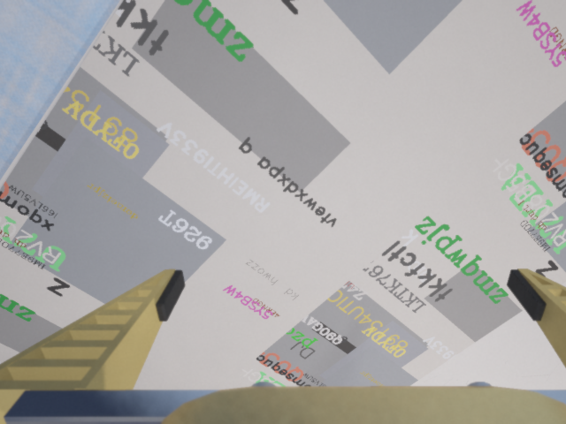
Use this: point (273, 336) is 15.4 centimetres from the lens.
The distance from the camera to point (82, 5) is 10.5 centimetres.
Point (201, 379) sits 16.7 centimetres from the camera.
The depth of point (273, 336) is 15.4 centimetres.
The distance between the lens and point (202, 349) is 15.9 centimetres.
